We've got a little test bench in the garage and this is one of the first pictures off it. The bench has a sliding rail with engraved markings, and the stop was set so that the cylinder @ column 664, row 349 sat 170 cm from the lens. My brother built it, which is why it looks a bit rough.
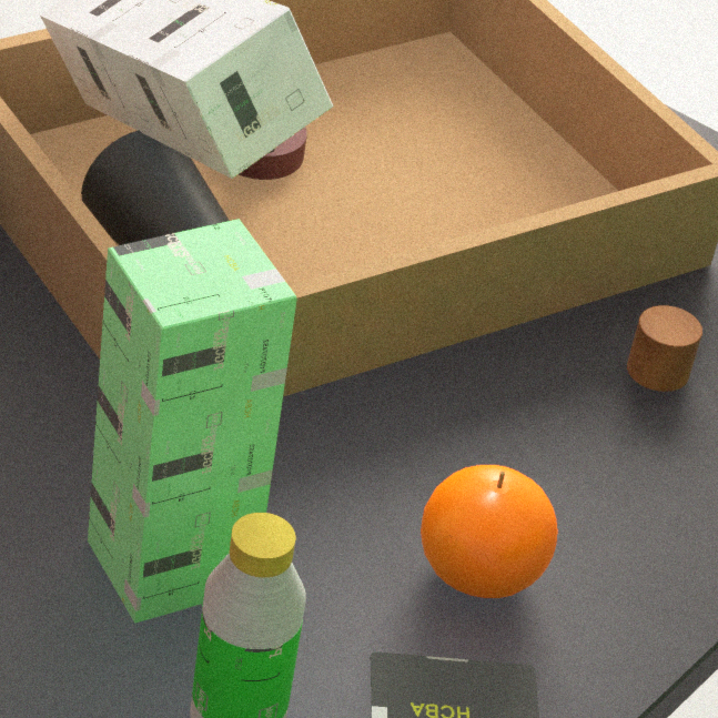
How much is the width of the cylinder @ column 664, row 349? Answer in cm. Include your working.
Depth ≈ 170.0 cm (your figure)
Endpoints: (634, 340), (694, 357)
Size in pixels = √((694 − 634)² + (357 − 340)²) = 62 px
Focal length ≈ 2280 px
Real size = depth × size in pixels / focal length = 170.0 × 62 / 2280 = 4.6 cm
